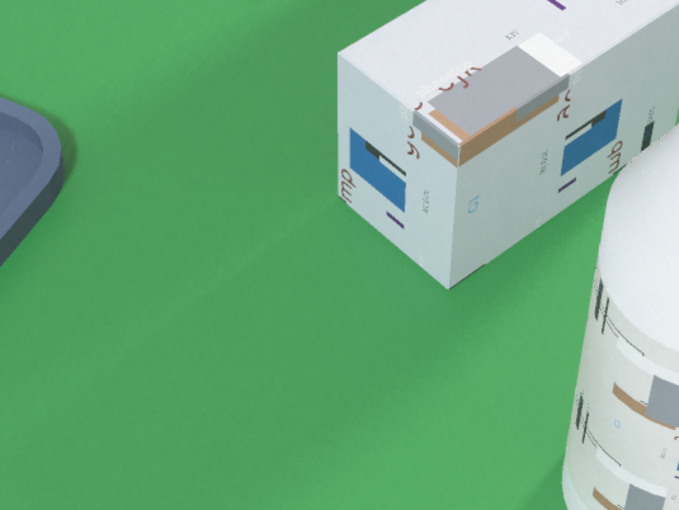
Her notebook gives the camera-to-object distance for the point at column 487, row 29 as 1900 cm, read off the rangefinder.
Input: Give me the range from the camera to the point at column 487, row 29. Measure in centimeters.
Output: 1900 cm can't be right. It looks like about 57.5 cm.
